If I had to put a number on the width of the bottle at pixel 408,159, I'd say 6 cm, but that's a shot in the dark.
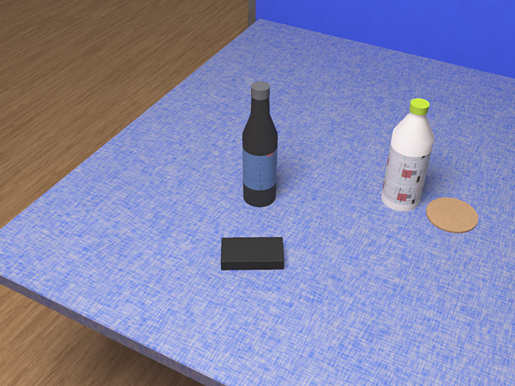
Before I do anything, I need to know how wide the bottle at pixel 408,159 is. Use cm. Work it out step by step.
Distance from the camera ≈ 102.2 cm
Edges: (389, 150), (429, 158)
Apparent size = √((429 - 389)² + (158 - 150)²) = 41 px
Focal length ≈ 610 px
Actual size = distance from the camera × apparent size / focal length = 102.2 × 41 / 610 = 6.9 cm
